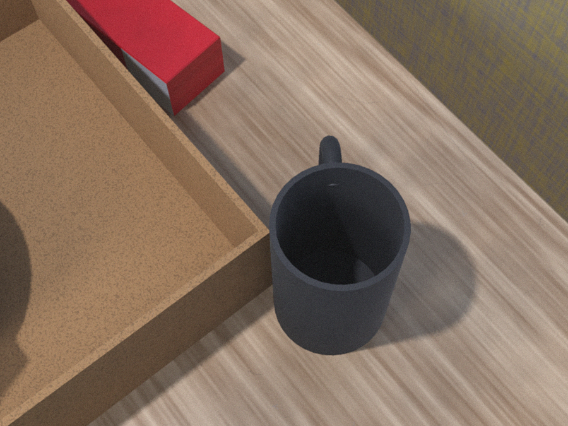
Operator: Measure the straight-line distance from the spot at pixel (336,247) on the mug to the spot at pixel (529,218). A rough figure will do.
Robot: 5 inches
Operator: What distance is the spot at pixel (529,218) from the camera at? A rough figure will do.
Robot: 19 inches
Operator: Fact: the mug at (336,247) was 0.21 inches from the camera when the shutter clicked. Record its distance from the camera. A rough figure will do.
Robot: That 0.21 inches doesn't fit this picture. I'd estimate 19 inches.
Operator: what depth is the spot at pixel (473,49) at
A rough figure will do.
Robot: 29 inches
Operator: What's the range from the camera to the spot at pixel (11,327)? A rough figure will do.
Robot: 18 inches
